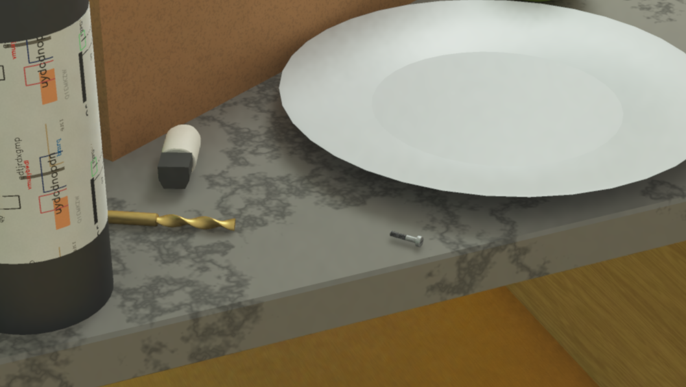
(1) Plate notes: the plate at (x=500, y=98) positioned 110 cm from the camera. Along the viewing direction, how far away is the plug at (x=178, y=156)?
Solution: It's 99 cm away.
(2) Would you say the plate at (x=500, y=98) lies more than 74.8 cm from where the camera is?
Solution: Yes
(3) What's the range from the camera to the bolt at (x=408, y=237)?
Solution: 93.1 cm from the camera.
